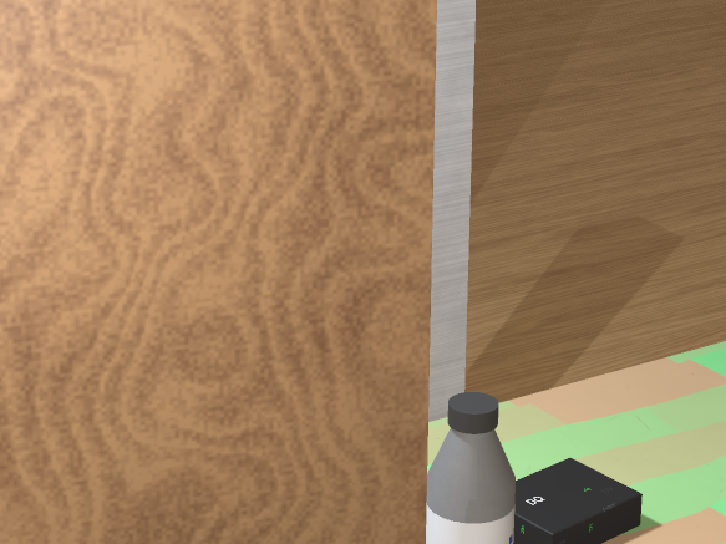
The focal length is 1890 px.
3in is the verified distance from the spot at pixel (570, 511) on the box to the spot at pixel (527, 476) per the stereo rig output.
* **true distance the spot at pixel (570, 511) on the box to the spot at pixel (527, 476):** 3in
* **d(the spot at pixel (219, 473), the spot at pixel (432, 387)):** 96.1in
